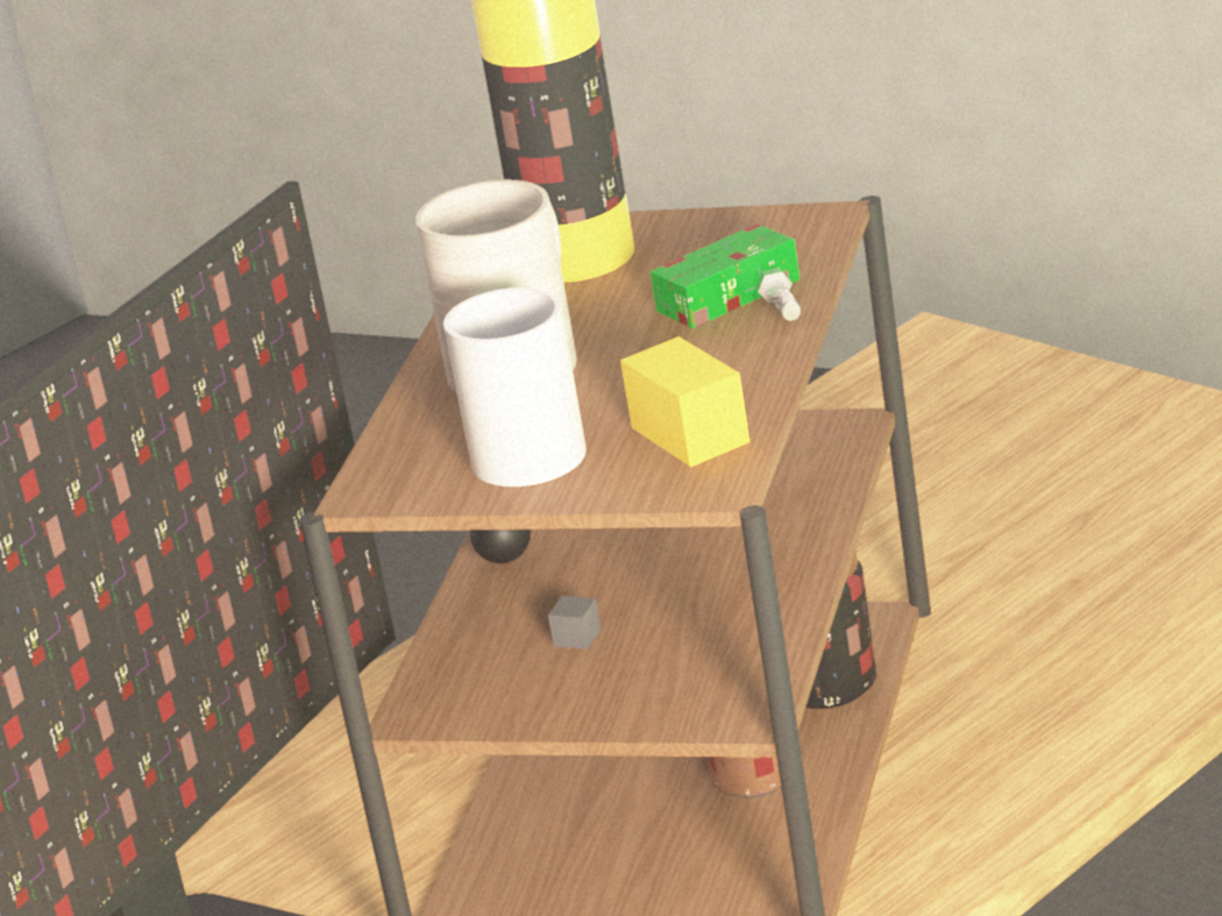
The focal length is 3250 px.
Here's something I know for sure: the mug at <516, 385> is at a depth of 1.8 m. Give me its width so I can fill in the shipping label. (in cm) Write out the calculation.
Distance from the camera = 180.0 cm (from the question)
Endpoints: (459, 397), (573, 376)
Size in pixels = sqrt((573 - 459)^2 + (397 - 376)^2) = 116 px
Actual size = distance from the camera * size in pixels / focal length = 180.0 * 116 / 3250 = 6.4 cm
